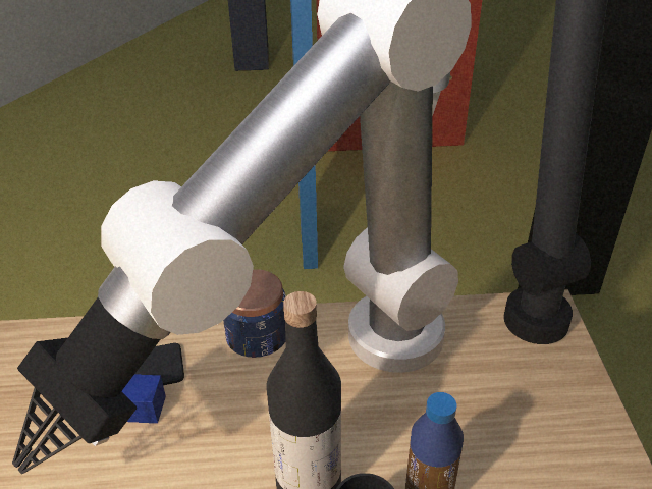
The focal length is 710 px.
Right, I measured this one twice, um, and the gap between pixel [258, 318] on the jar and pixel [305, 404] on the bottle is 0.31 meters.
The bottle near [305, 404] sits 0.79 meters from the camera.
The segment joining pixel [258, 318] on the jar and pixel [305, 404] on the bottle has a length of 0.31 meters.
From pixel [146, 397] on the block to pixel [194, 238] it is 0.4 meters.
